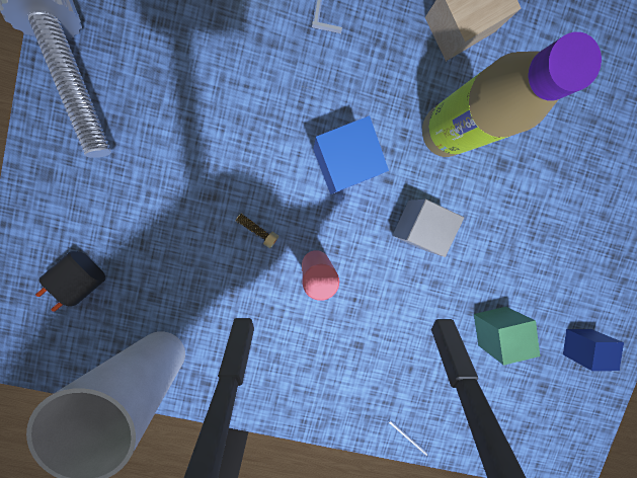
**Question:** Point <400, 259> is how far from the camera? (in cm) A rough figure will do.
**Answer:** Approx. 28 centimetres.

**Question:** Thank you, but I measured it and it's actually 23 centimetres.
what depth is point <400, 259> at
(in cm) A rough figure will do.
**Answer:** 23 centimetres.

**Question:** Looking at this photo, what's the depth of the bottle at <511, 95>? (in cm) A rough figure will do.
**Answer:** Approx. 14 centimetres.

